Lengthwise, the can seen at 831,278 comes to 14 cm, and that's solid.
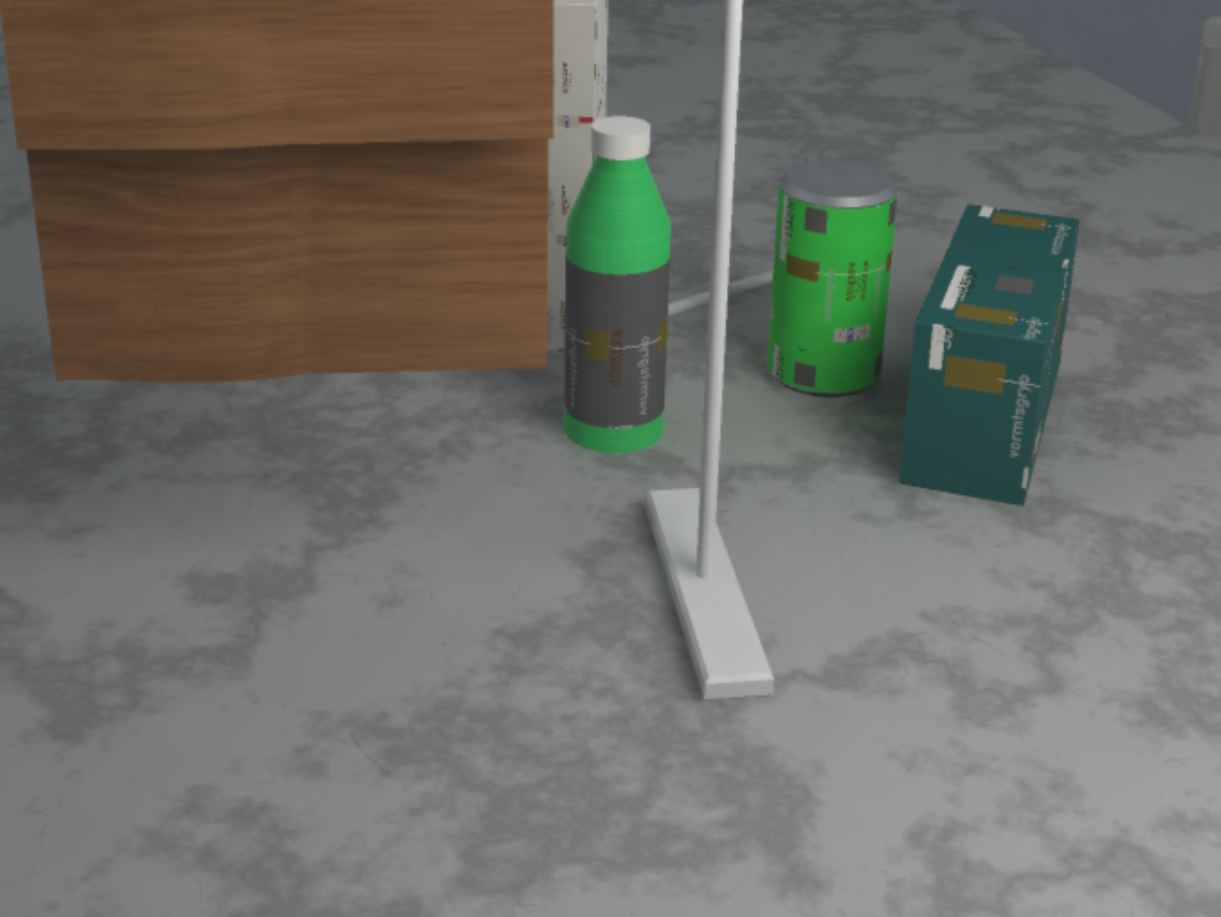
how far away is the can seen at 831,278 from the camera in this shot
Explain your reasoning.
Physical size = 14.0 cm (as stated)
Endpoints: (823, 394), (839, 161)
Size in the image = √((839 − 823)² + (394 − 161)²) = 234 px
Focal length ≈ 1820 px
Depth = focal length × physical size ÷ size in the image = 1820 × 14.0 ÷ 234 = 108.9 cm
